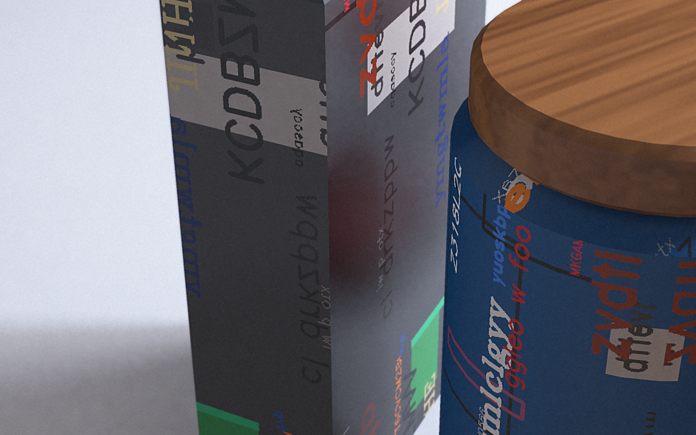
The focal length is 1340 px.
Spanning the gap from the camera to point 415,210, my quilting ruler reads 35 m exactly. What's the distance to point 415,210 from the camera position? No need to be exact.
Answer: It looks closer to 35 centimeters, so I'd double-check that 35 m.
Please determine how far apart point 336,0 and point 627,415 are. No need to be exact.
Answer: Roughly 10 centimeters
